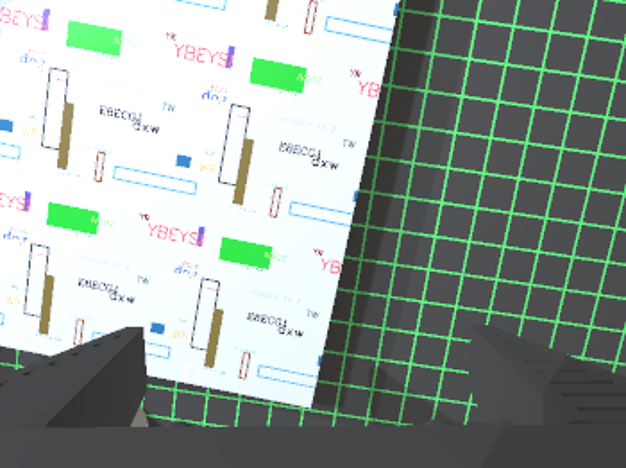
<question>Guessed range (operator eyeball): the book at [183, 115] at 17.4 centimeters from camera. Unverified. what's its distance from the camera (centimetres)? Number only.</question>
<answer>20.1</answer>
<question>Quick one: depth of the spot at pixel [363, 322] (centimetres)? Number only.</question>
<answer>24.1</answer>
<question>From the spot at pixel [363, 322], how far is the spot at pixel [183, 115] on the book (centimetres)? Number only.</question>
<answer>11.3</answer>
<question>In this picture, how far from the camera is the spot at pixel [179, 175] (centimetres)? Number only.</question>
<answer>20.6</answer>
